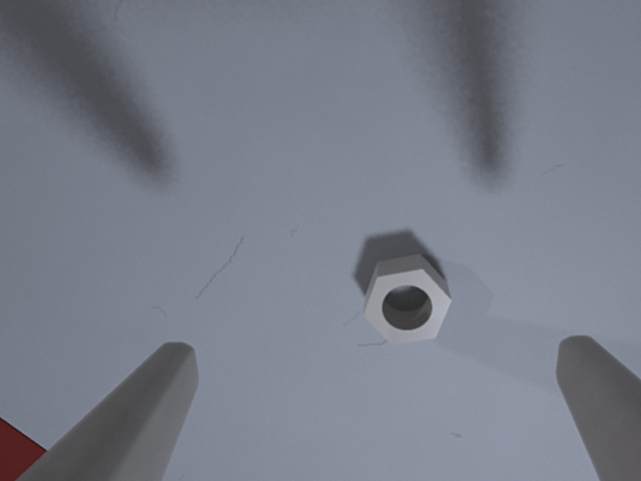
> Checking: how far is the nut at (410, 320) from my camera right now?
14.8 cm
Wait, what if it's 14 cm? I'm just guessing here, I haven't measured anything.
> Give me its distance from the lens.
14.8 cm
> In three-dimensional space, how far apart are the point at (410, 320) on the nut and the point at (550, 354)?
4.1 cm
